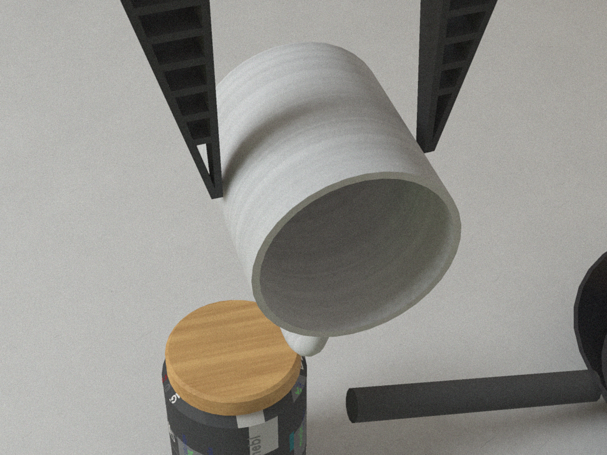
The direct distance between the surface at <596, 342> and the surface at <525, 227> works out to 14.1 centimeters.
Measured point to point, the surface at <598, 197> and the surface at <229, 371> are 44.4 centimeters apart.
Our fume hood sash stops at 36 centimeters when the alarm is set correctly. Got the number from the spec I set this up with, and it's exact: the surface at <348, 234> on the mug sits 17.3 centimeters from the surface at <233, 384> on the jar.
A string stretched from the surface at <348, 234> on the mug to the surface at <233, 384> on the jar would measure 17.3 centimeters.
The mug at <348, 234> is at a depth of 44.1 centimeters.
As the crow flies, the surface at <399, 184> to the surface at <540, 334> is 39.9 centimeters.
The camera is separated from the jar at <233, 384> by 58.3 centimeters.
